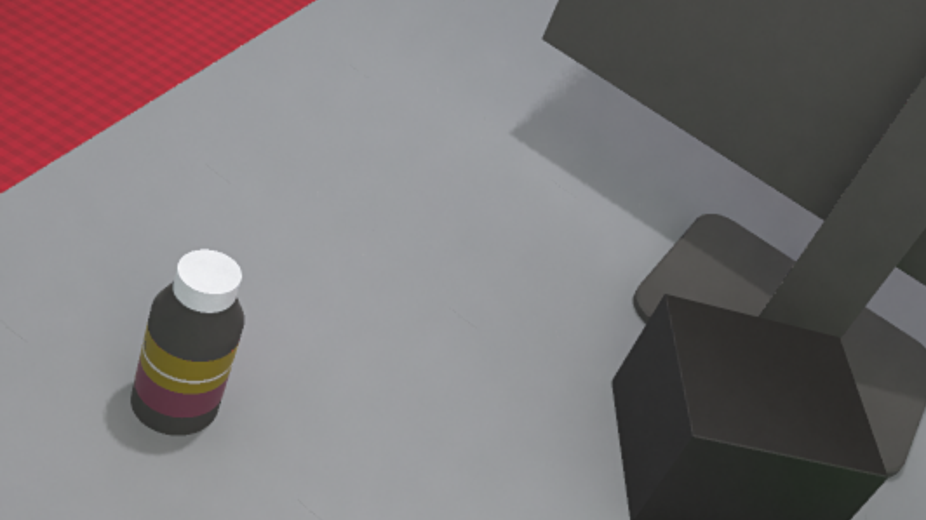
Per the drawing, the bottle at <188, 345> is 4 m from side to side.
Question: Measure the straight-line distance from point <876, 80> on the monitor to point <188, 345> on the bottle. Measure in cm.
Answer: 45cm

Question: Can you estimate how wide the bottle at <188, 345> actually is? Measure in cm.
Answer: Roughly 4cm. The 4 m figure must have the wrong number or unit.

